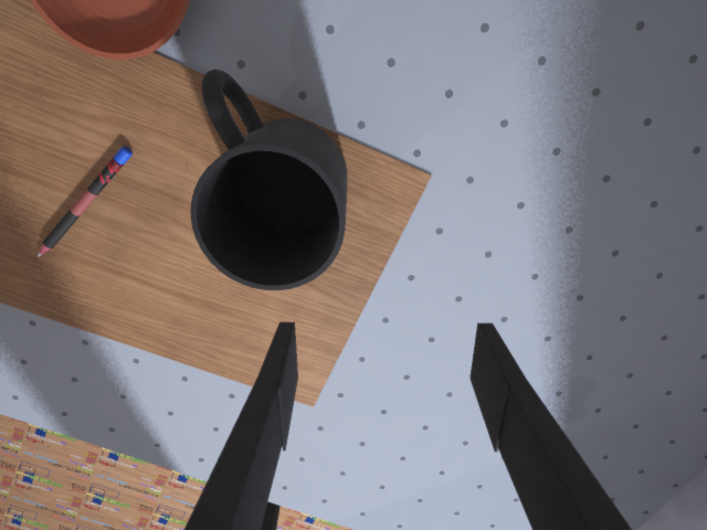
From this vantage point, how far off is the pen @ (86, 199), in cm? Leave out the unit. 30.9
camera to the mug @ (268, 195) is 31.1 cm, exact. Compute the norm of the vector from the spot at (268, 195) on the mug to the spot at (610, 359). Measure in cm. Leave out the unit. 29.6
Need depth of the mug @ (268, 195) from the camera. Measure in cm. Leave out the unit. 31.1
